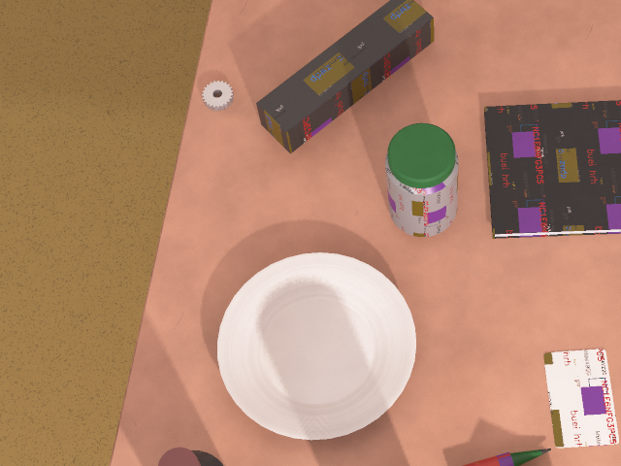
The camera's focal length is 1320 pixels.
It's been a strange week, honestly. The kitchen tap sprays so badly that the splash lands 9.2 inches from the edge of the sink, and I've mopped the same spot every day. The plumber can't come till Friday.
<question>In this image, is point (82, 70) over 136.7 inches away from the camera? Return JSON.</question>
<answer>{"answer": false}</answer>
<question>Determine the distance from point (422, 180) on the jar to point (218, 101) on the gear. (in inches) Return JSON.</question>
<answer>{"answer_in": 10.5}</answer>
